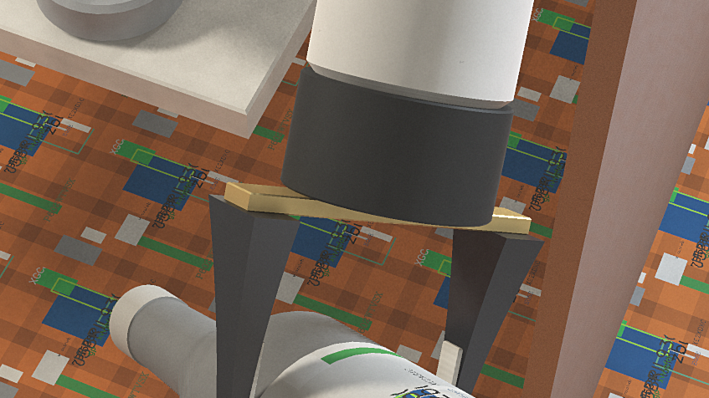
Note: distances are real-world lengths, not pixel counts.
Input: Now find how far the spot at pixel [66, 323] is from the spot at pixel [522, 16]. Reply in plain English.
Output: That's roughly 1331 millimeters.
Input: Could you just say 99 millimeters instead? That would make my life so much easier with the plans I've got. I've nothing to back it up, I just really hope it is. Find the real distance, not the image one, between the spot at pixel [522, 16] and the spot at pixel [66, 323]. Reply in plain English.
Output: Estimated: 1331 millimeters.
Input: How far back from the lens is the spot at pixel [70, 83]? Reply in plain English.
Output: Roughly 1985 millimeters from the viewpoint.
